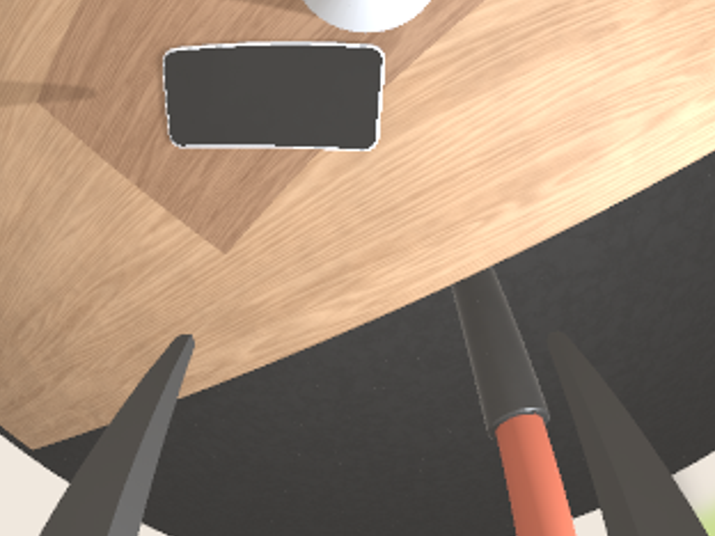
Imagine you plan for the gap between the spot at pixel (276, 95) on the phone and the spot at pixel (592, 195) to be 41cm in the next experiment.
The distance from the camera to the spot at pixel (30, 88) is 24cm.
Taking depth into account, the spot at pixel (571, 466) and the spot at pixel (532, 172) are 270cm apart.
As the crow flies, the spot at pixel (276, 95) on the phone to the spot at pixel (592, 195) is 27cm.
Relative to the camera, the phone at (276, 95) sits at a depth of 25cm.
